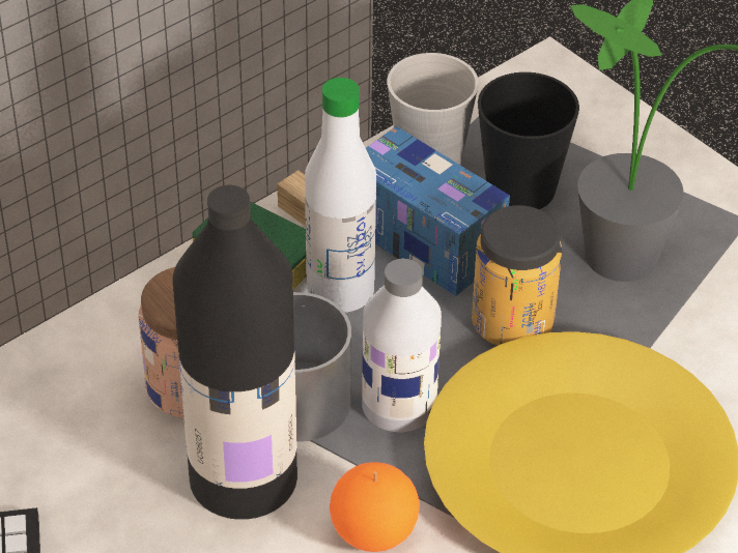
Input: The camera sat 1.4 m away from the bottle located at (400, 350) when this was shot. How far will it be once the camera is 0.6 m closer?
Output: 0.8 m
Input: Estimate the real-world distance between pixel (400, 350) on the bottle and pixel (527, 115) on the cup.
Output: Approx. 0.3 m
